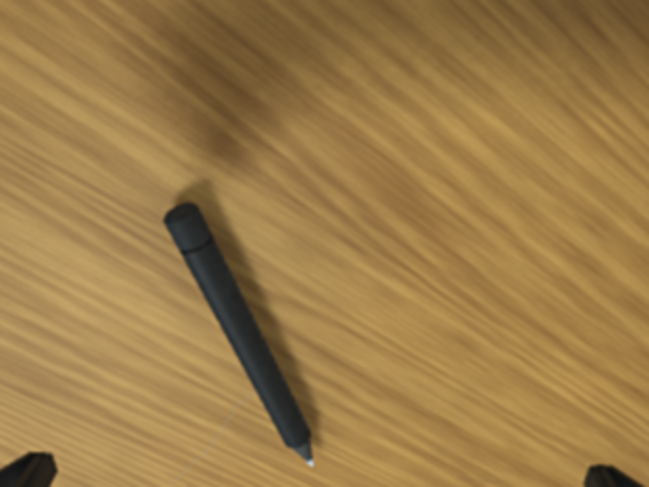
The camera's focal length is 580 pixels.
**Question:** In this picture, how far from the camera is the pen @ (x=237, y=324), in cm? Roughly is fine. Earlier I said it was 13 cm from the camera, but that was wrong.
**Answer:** 16 cm.

